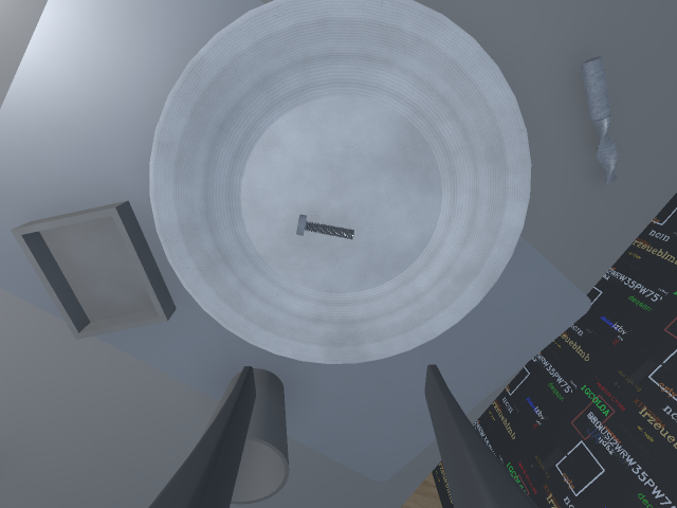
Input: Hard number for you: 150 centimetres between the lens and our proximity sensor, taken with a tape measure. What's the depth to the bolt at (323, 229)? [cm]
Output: Its depth is about 26.3 centimetres.
